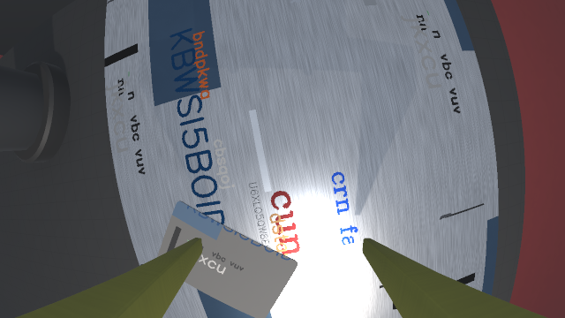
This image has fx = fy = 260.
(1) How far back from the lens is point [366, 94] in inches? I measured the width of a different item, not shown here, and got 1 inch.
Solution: Around 5.7 inches
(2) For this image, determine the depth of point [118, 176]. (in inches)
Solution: Around 6.2 inches
